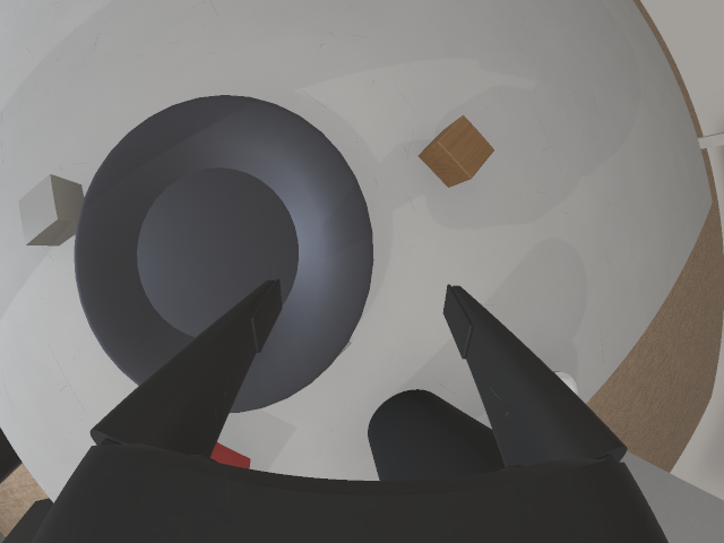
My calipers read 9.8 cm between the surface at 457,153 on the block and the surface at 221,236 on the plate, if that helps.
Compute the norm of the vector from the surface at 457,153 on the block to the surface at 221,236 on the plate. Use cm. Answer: 9.8 cm
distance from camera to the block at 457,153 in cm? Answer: approx. 11.1 cm
